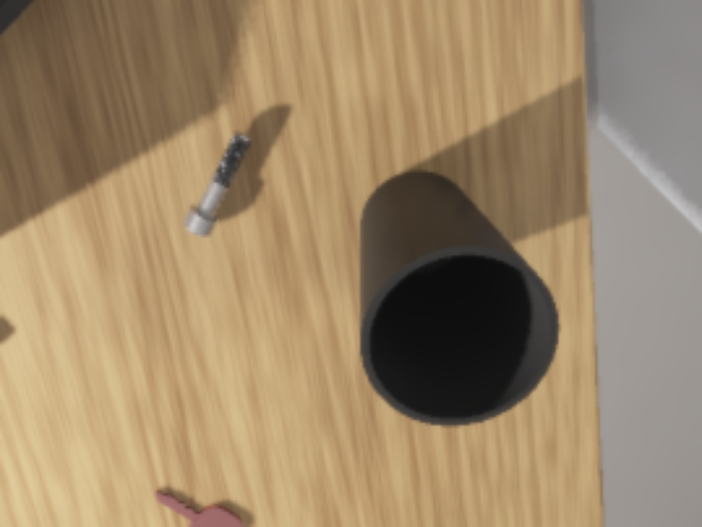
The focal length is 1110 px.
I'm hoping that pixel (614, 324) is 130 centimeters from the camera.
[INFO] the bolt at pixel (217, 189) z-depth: 44.4 centimeters
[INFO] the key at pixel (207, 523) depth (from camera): 51.4 centimeters
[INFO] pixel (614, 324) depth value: 143.4 centimeters
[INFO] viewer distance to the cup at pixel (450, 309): 44.4 centimeters
